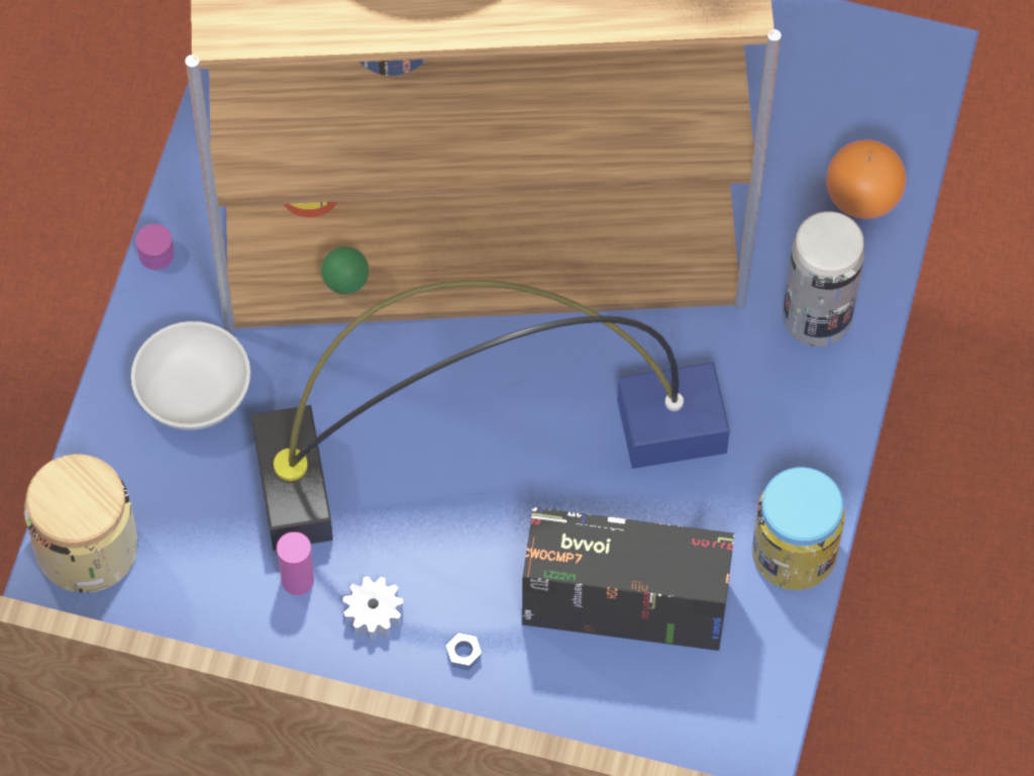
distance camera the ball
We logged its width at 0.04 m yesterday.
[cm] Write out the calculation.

Physical size = 4.0 cm, as given
Edge pixels: (321, 270), (369, 270)
Size in the image = 369 − 321 = 48 px
Focal length ≈ 3620 px
Distance = focal length × physical size / size in the image = 3620 × 4.0 / 48 = 301.7 cm
